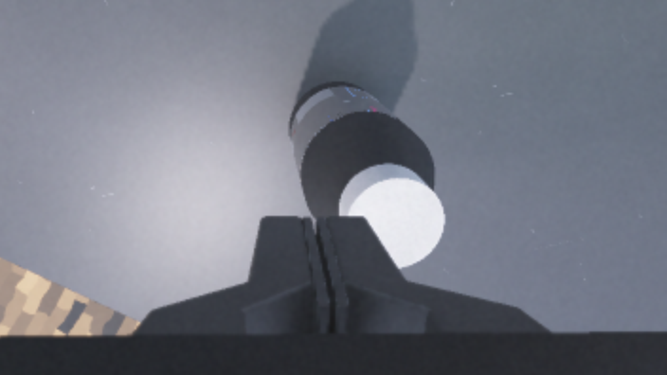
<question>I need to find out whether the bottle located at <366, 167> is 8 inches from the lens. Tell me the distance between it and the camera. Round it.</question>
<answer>6 inches</answer>
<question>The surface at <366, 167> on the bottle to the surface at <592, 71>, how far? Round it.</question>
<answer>7 inches</answer>
